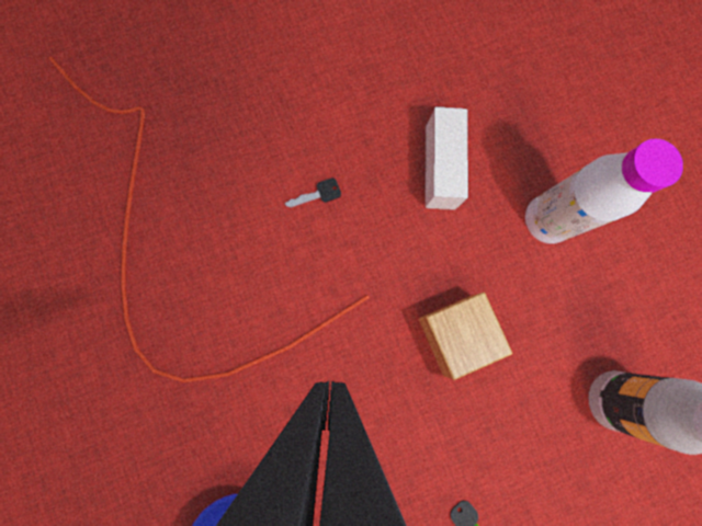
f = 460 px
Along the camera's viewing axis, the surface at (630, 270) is 41 cm out.
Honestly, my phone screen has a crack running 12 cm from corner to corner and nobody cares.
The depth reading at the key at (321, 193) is 40 cm.
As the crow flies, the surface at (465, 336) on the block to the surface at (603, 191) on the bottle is 14 cm.
